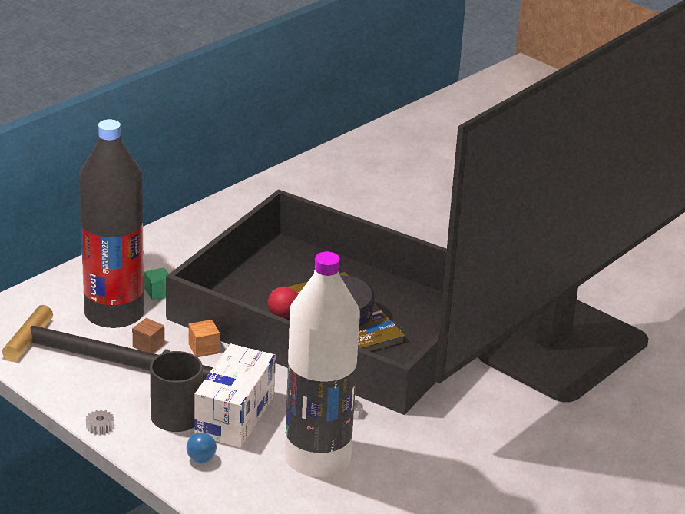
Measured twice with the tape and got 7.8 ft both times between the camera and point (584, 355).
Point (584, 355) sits 7.8 ft from the camera.
